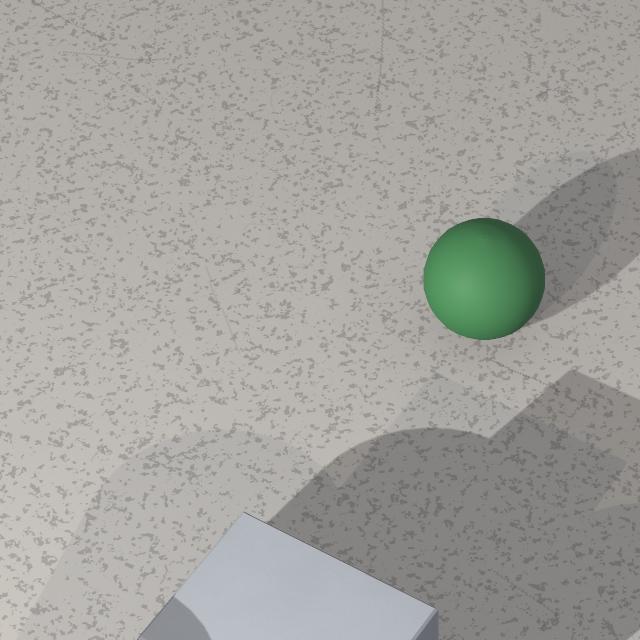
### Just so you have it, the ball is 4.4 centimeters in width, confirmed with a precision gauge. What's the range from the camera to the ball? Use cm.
about 91.7 centimeters

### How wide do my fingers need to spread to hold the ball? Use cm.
4.4 centimeters

